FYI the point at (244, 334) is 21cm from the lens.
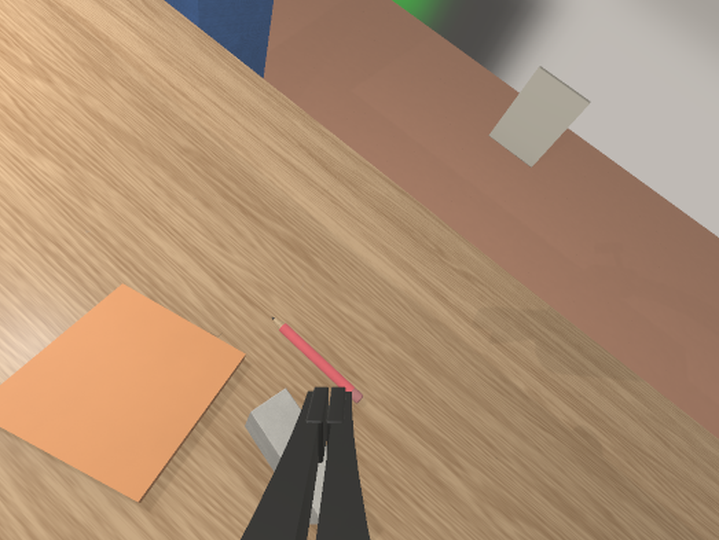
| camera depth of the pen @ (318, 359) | 21cm |
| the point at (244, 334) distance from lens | 21cm |
